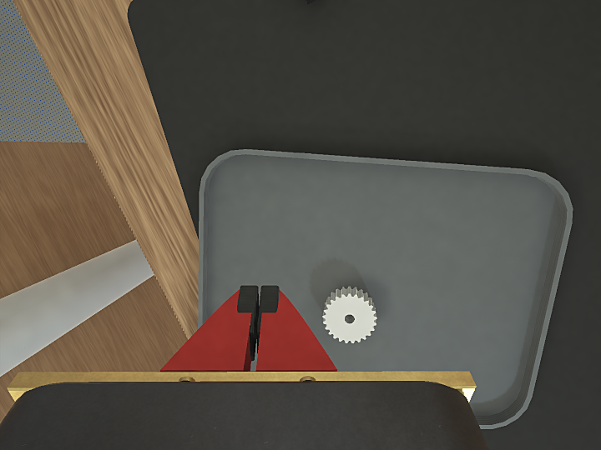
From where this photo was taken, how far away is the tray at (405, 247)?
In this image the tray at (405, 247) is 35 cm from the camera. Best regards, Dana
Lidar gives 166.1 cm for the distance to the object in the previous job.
35 cm

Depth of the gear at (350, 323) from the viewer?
35.2 cm

